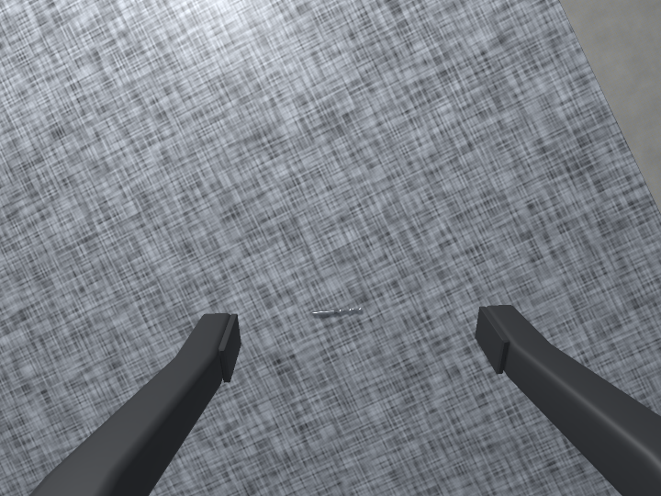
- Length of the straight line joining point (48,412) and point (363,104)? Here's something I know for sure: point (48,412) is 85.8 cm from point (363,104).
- 85.8 cm
